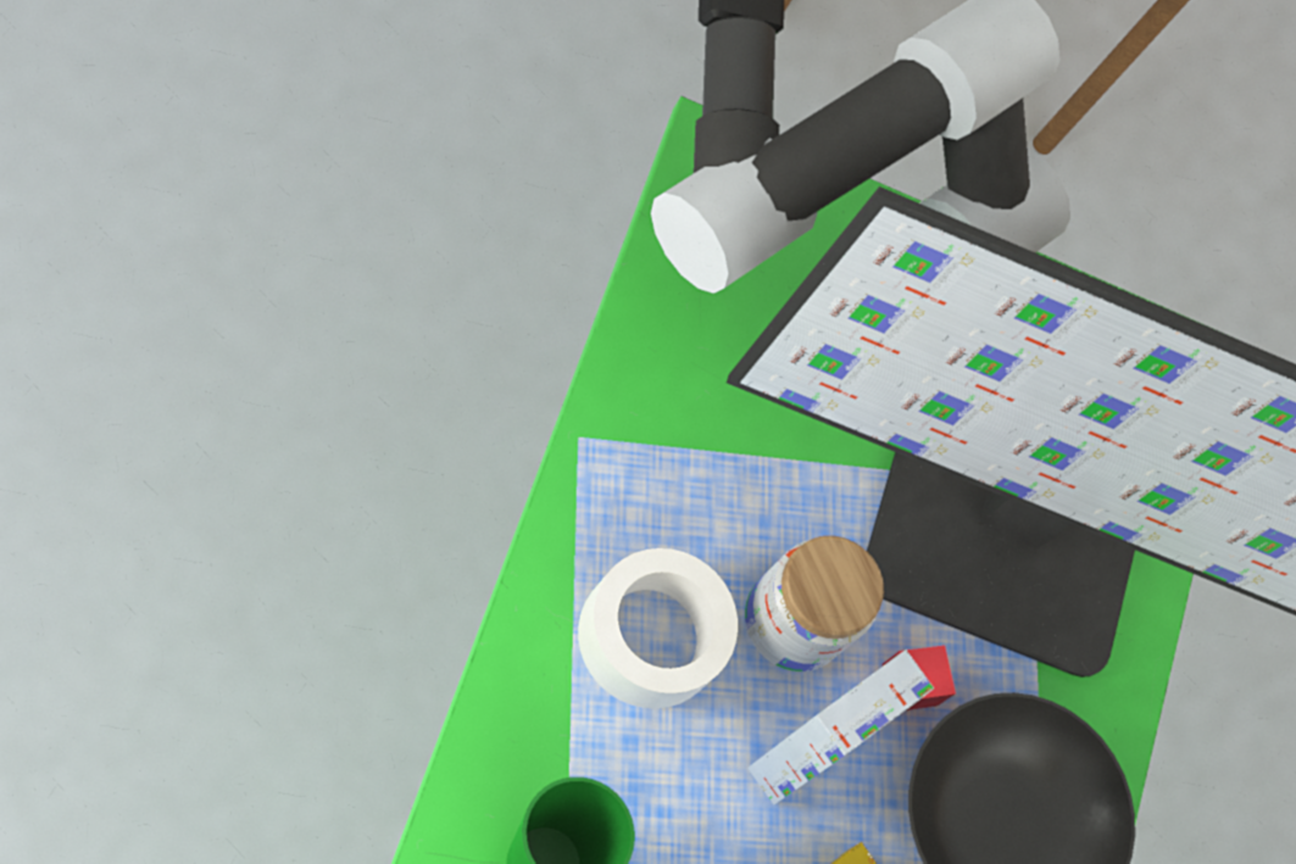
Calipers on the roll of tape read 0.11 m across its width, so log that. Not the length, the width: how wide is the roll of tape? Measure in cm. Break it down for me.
Physical size ≈ 11.0 cm (given)
So the width is 11.0 cm.
